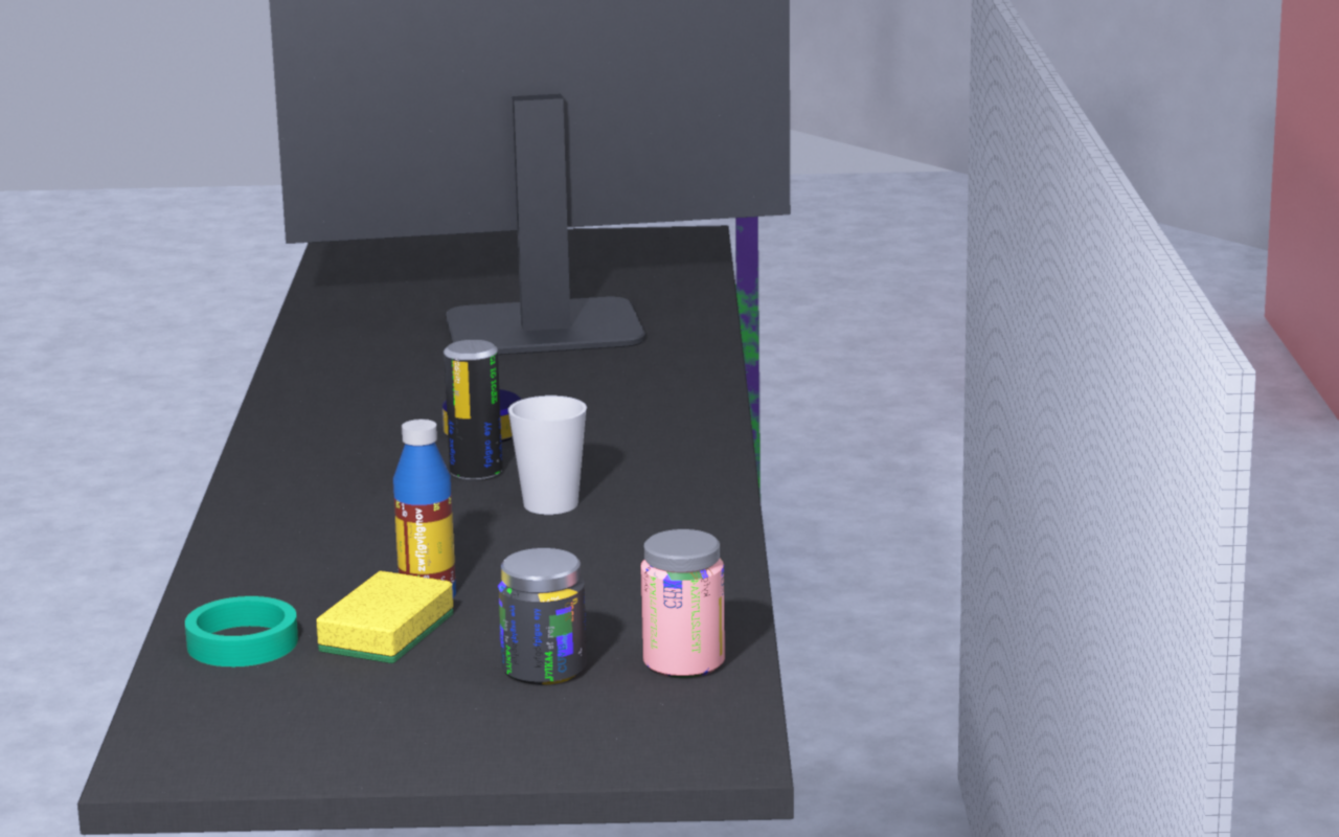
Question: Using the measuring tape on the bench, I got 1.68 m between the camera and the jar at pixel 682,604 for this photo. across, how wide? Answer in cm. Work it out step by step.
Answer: Depth = 168.0 cm (as stated)
Endpoints: (643, 604), (723, 603)
Apparent size = sqrt((723 - 643)**2 + (604 - 603)**2) = 80 px
Focal length ~ 2760 px
Real size = depth * apparent size / focal length = 168.0 * 80 / 2760 = 4.9 cm
